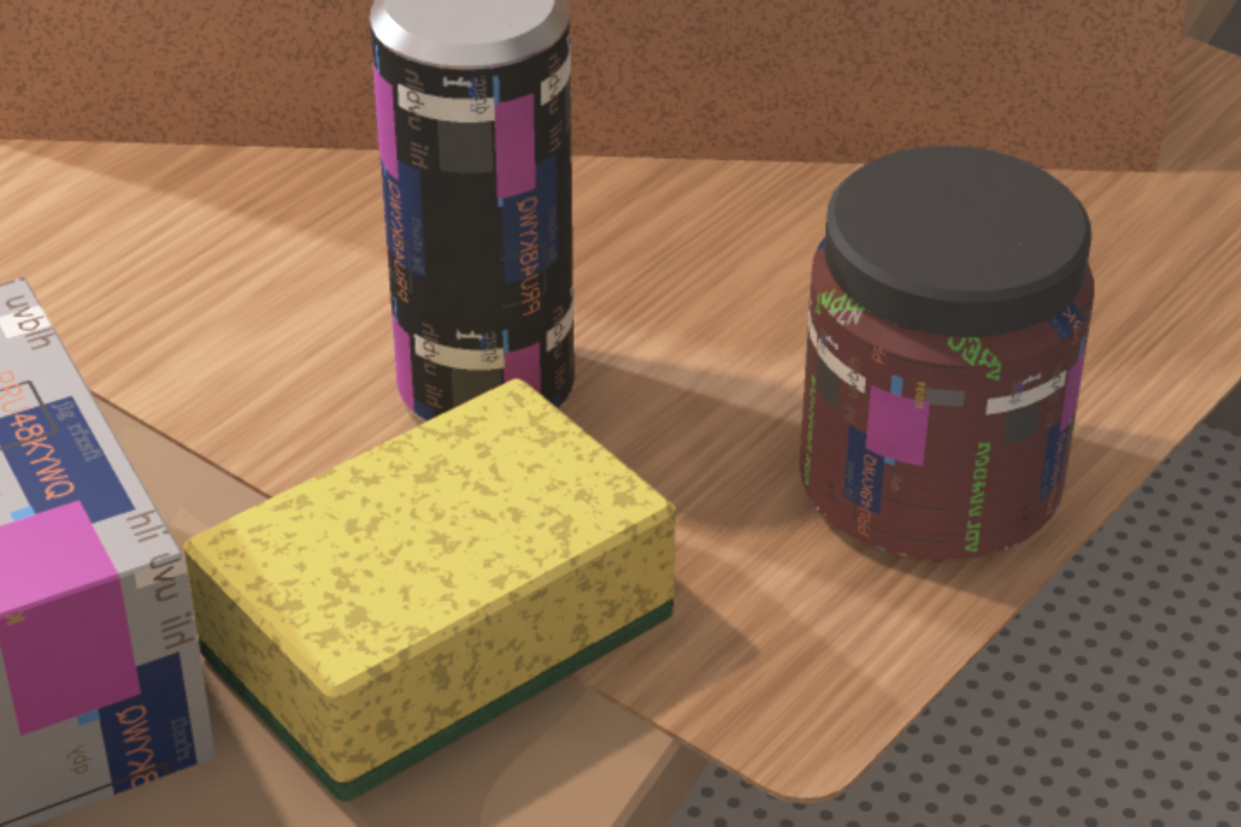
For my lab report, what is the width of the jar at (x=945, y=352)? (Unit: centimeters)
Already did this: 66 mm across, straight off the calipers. 6.6
